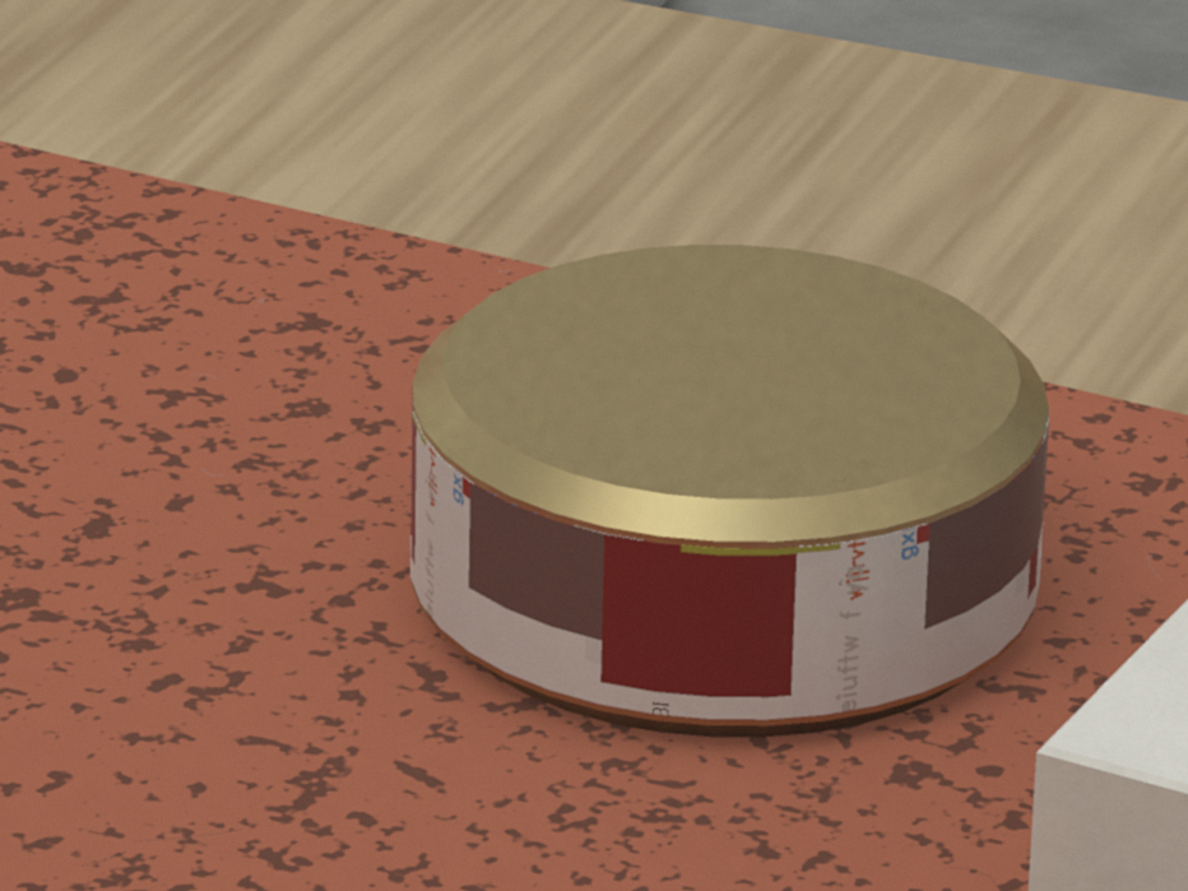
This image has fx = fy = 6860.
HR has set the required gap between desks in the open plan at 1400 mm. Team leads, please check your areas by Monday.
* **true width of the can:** 84 mm
